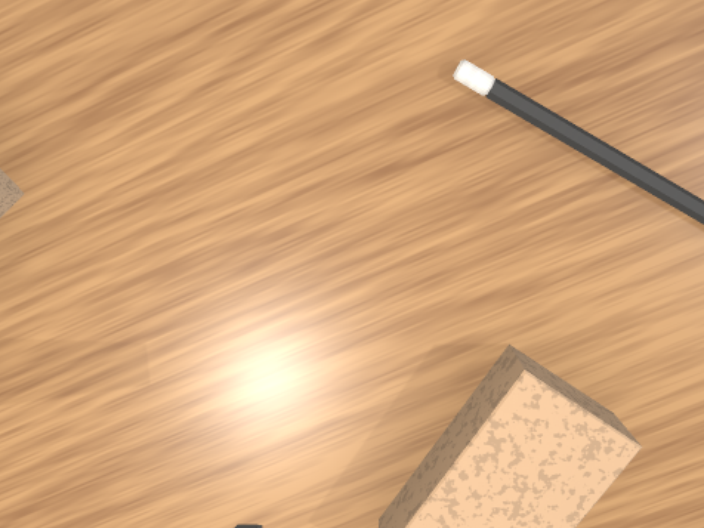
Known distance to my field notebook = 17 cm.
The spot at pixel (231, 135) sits 23.1 cm from the camera.
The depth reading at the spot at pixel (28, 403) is 25.6 cm.
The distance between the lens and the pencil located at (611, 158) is 21.7 cm.
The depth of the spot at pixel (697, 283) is 22.9 cm.
